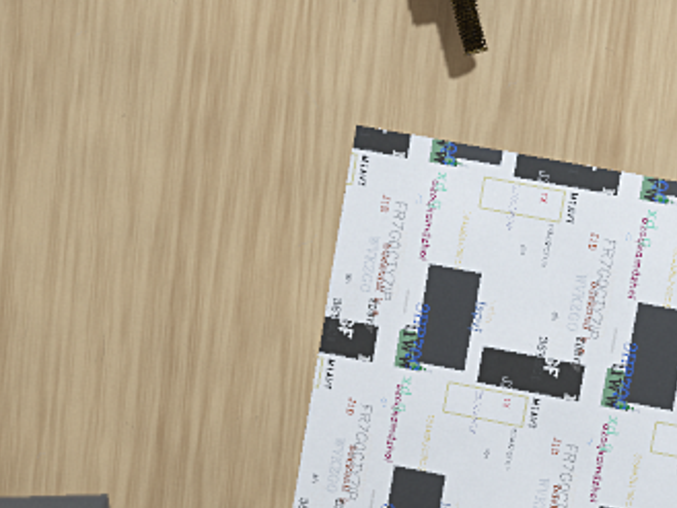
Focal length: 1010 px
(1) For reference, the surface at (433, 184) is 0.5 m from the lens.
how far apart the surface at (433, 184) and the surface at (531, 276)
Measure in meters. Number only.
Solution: 0.068
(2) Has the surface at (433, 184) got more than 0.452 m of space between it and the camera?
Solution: yes
